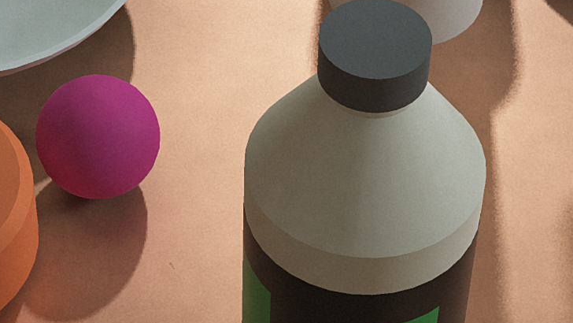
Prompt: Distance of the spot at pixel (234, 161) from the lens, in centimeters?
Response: Approximately 73.9 centimetres

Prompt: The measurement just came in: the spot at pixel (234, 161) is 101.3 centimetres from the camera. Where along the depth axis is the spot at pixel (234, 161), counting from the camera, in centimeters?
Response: 101.3 centimetres

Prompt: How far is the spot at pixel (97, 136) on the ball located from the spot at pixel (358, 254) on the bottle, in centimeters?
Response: Approximately 21.6 centimetres

